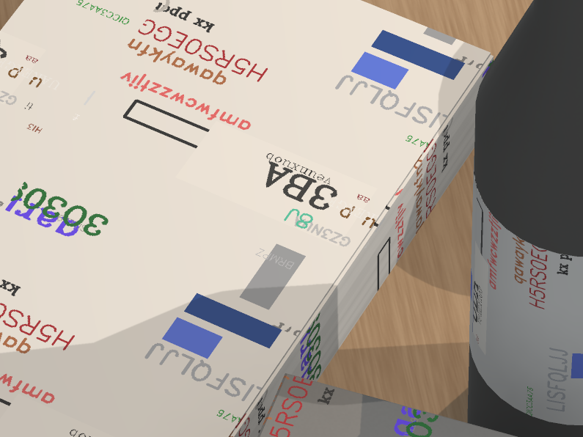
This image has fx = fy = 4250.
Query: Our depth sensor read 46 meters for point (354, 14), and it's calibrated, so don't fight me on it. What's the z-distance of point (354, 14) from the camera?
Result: 46 meters can't be right. It looks like about 1.3 meters.
